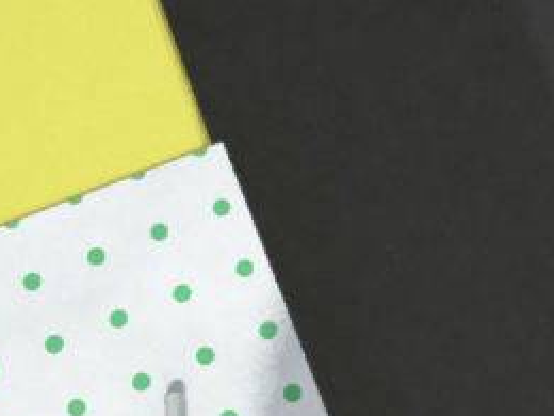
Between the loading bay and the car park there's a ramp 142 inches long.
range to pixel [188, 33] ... 48 inches
